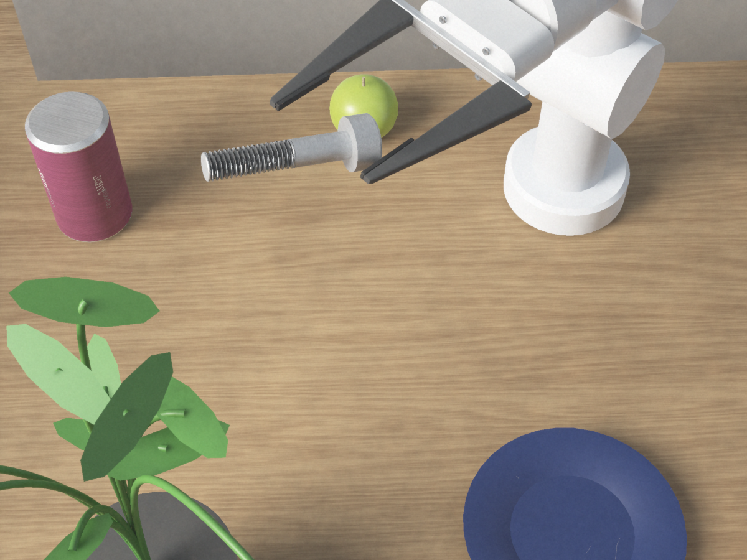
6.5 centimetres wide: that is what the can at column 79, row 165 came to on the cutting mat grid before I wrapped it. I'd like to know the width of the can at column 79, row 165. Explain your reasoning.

Real size ≈ 6.5 cm (given)
No estimate is needed, so the answer is 6.5 cm.
